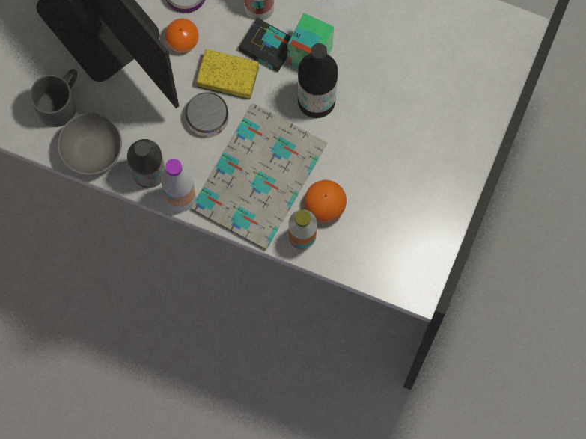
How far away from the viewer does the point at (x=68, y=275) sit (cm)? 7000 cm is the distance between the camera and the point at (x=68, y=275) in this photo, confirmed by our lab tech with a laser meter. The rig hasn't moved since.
That 7000 cm doesn't fit this picture. I'd estimate 436 cm.

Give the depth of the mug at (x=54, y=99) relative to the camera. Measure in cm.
about 360 cm

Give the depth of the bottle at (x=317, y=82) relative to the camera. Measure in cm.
about 340 cm

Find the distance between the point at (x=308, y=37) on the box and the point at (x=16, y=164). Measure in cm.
about 118 cm

